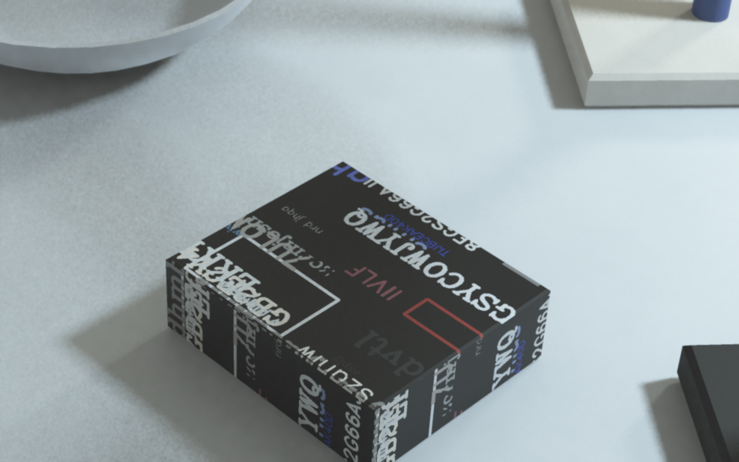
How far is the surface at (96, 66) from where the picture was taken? 61.5 centimetres
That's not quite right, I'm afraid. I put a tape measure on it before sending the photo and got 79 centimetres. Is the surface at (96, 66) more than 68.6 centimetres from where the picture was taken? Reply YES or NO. YES
